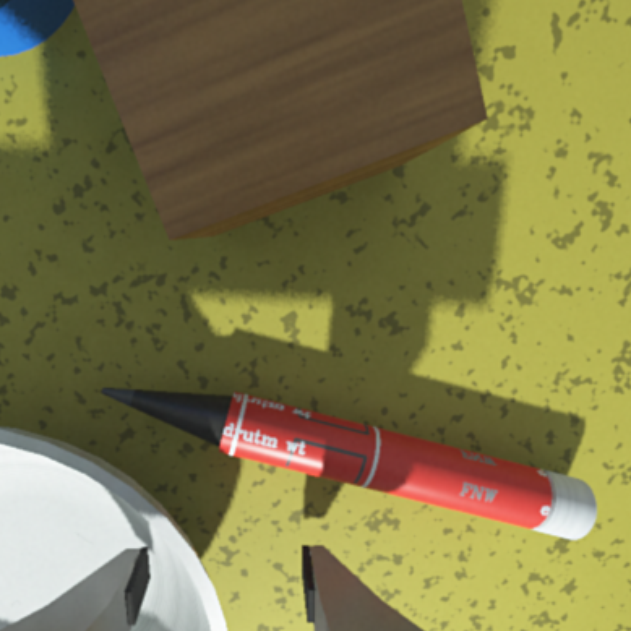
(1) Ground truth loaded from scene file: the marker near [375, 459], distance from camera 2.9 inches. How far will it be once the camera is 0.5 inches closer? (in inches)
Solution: 2.4 inches
